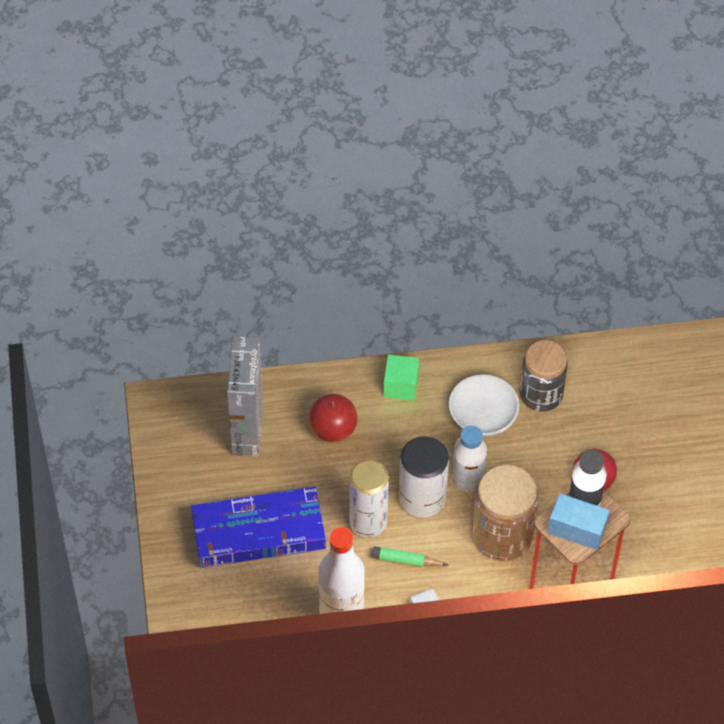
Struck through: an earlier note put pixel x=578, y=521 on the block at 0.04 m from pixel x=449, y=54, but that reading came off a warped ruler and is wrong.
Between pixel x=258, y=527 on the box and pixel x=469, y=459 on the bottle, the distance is 0.31 m.
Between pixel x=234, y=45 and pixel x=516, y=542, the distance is 1.98 m.
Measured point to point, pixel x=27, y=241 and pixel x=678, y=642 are 2.24 m apart.
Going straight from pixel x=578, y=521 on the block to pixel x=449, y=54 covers 2.06 m.
